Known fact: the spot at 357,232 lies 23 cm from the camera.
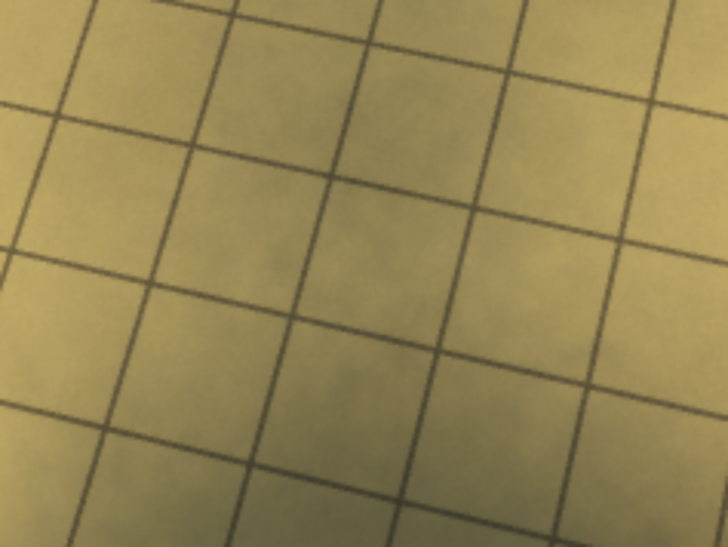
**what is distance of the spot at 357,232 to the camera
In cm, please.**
23

